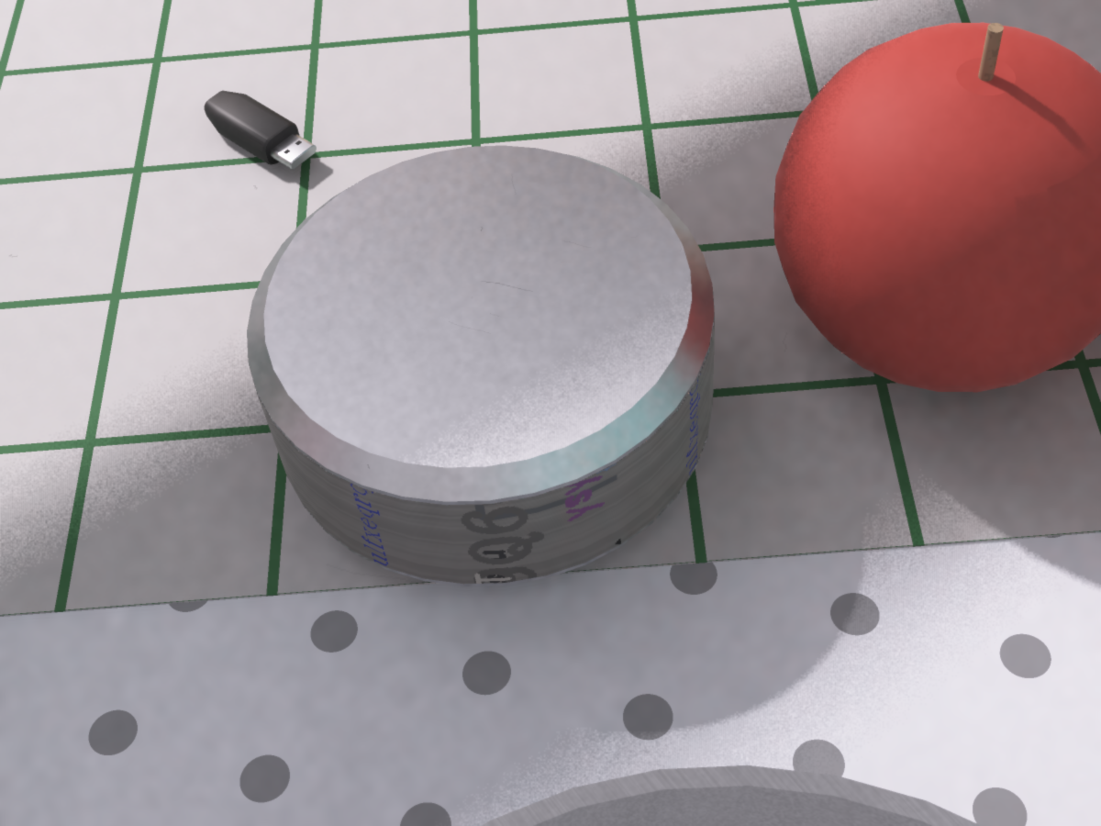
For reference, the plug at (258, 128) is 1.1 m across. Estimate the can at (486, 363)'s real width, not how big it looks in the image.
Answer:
8.1 cm
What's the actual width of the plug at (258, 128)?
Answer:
1.1 m can't be right. It looks like about 1.1 cm.
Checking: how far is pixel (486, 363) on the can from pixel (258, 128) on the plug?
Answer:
11.4 cm
